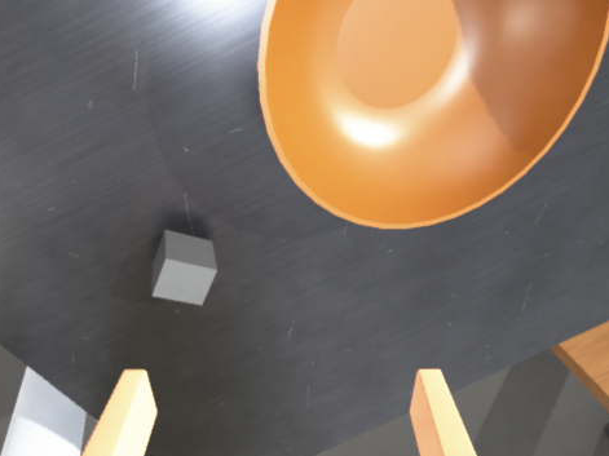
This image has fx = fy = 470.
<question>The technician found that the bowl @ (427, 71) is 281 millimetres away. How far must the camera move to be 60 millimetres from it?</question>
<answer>221 millimetres.</answer>
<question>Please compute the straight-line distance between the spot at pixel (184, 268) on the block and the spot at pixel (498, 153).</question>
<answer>197 millimetres.</answer>
